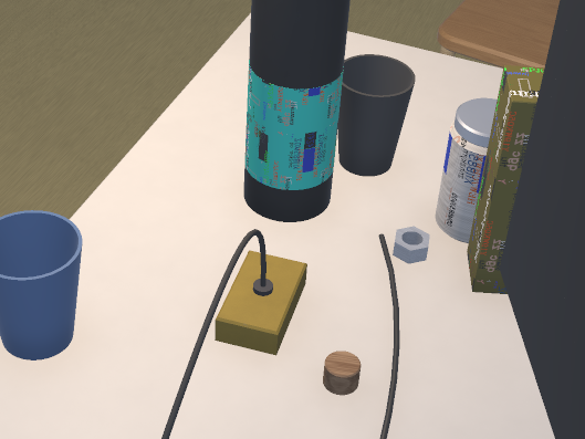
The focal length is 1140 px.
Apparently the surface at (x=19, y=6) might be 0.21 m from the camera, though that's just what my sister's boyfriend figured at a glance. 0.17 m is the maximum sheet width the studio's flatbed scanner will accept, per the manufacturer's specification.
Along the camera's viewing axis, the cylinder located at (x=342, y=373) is 0.94 m out.
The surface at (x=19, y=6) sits 2.93 m from the camera.
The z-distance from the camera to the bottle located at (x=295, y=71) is 1.01 m.
